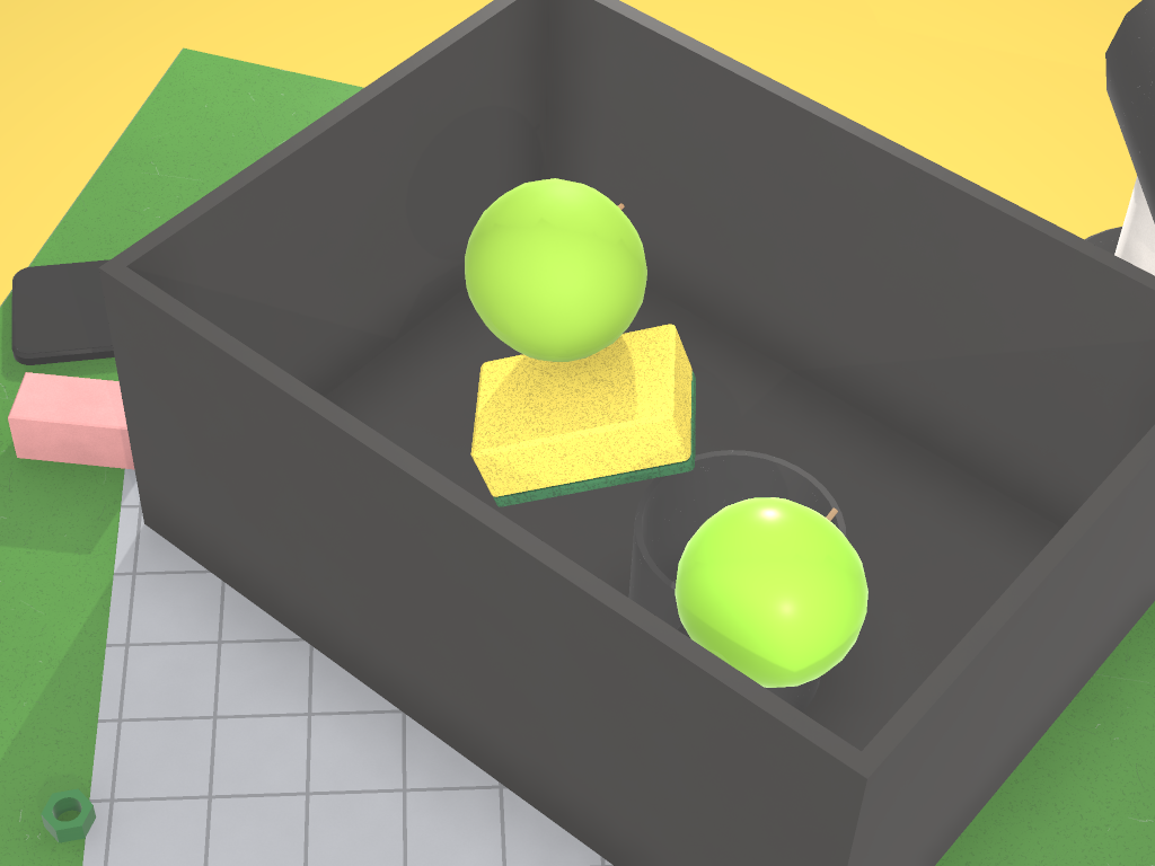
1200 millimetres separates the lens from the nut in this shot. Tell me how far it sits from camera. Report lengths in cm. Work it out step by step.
Distance = 120.0 cm, as given
No estimate is needed, so the answer is 120.0 cm.
